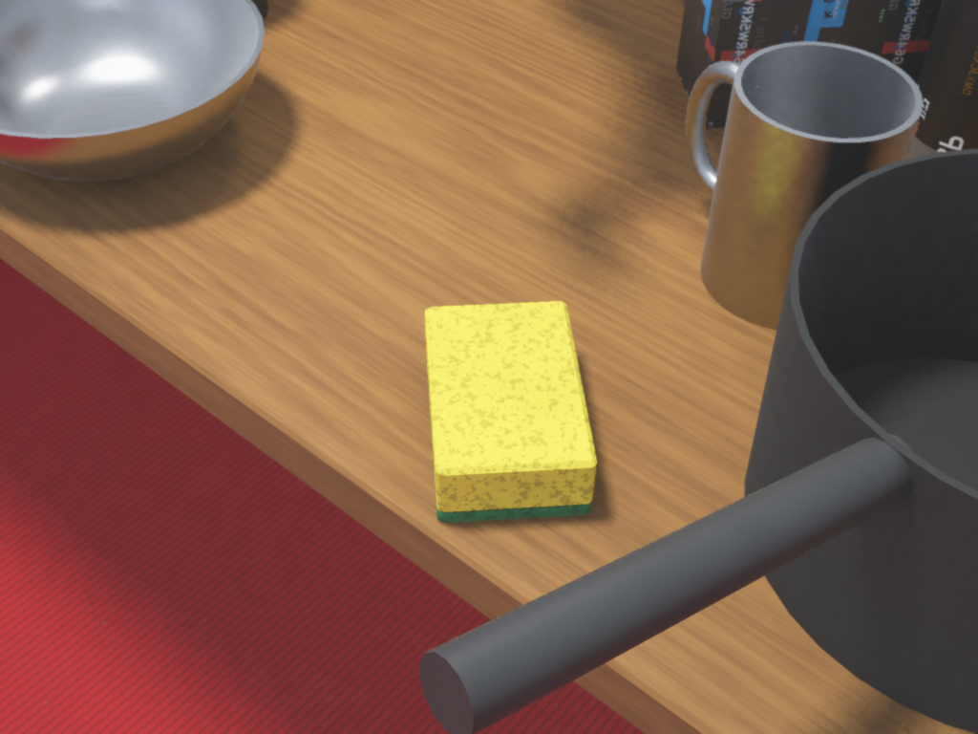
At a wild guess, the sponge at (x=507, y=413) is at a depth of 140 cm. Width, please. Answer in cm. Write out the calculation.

Distance ~ 49.0 cm
Edges: (430, 416), (585, 405)
Apparent size = sqrt((585 - 430)**2 + (416 - 405)**2) = 155 px
Focal length ~ 1210 px
Physical size = distance * apparent size / focal length = 49.0 * 155 / 1210 = 6.3 cm
